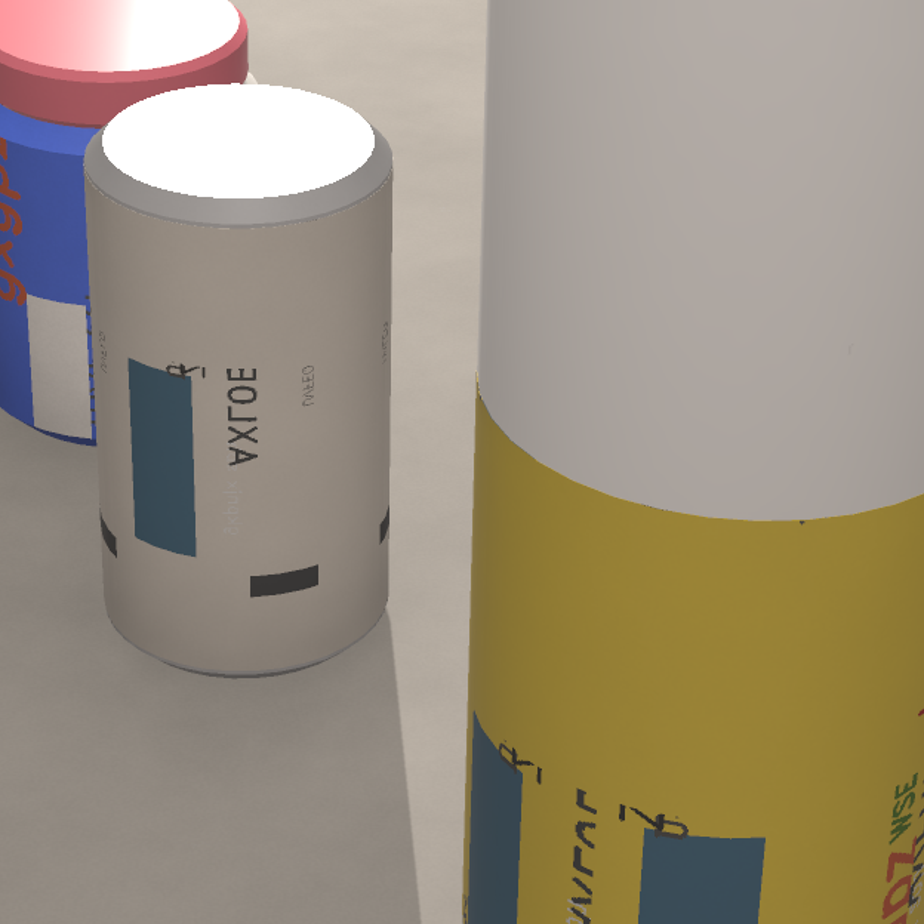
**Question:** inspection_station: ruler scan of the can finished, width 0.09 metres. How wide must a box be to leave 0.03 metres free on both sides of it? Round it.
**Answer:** That comes to 0.15 metres.

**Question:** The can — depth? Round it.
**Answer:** Depth: 0.87 metres.

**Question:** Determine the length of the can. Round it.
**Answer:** 0.19 metres end to end.

